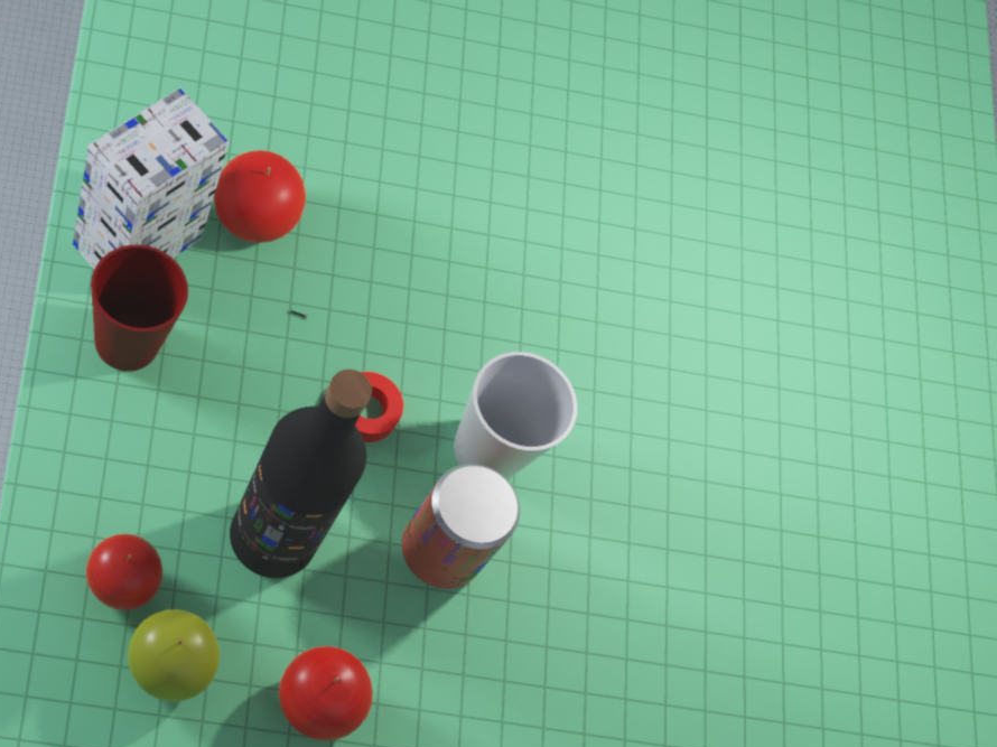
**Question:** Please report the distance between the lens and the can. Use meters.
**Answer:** 1.45 m

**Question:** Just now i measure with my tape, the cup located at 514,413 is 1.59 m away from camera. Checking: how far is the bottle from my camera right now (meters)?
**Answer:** 1.34 m

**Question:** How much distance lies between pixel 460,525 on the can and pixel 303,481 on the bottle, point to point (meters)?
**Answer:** 0.17 m

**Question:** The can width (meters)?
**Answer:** 0.07 m

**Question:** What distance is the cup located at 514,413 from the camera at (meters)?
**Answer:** 1.59 m

